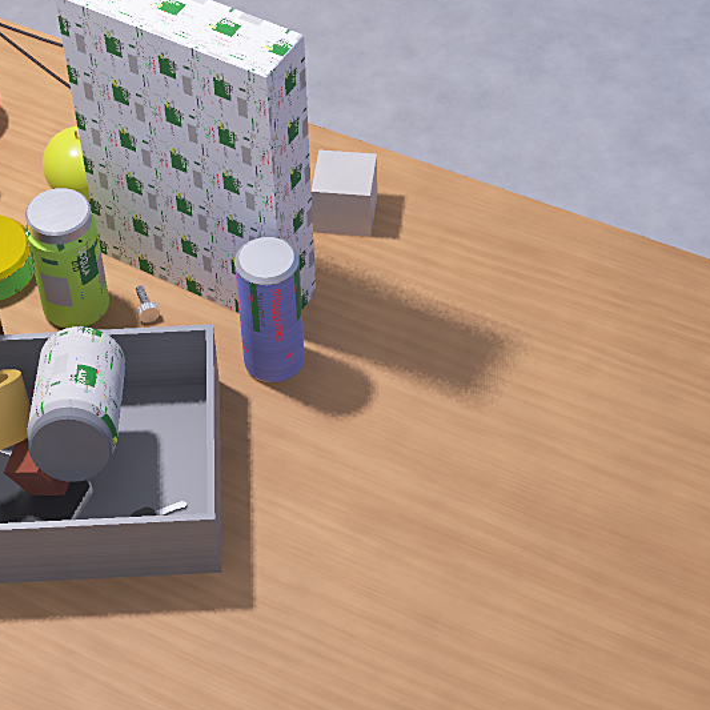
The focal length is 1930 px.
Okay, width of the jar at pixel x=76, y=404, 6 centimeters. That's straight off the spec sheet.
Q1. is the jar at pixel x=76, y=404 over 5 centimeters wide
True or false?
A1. true

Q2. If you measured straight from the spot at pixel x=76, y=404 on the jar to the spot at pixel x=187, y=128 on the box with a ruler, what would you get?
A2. 23 centimeters

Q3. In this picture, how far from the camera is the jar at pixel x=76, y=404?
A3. 135 centimeters

